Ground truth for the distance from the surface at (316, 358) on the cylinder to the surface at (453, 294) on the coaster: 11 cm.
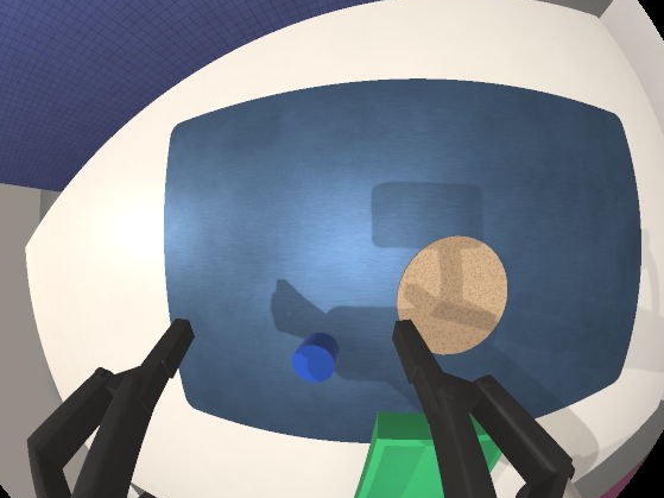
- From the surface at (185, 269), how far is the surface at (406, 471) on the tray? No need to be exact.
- It comes to 31 cm.
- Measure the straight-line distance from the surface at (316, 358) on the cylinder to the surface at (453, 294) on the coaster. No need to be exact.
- From what you told me, 11 cm.
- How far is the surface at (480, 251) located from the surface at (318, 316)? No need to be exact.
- Straight line: 13 cm.
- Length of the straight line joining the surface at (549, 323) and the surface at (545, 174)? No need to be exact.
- It comes to 13 cm.
